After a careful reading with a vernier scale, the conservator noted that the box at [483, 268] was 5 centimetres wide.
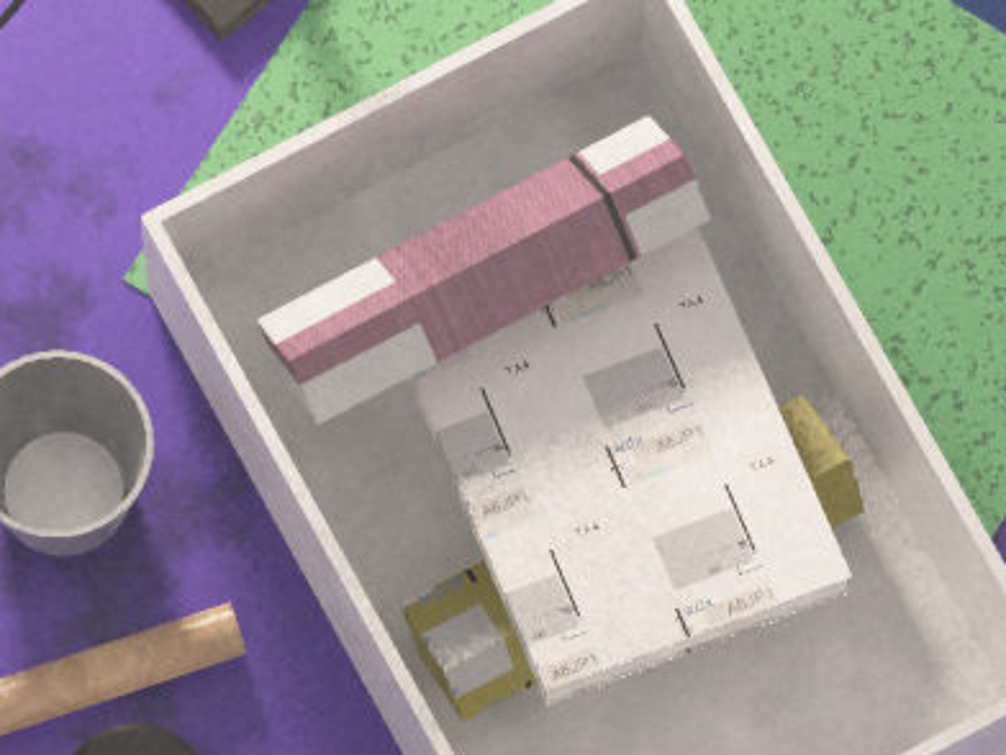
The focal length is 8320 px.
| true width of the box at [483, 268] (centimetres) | 5 |
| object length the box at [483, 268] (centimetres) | 19 |
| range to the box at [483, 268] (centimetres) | 338 |
